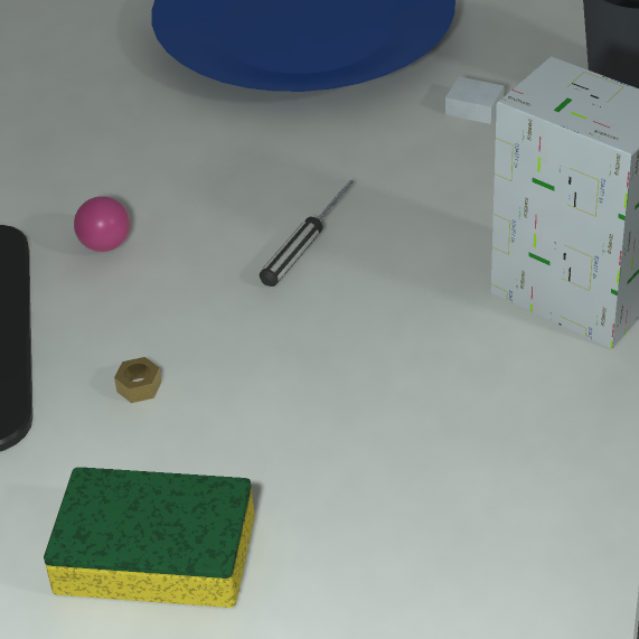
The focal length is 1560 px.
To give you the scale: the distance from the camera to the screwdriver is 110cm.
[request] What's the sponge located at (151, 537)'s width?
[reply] 7.4cm
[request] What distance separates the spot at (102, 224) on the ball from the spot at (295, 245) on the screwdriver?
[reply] 13.7cm
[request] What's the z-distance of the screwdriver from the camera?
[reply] 110cm
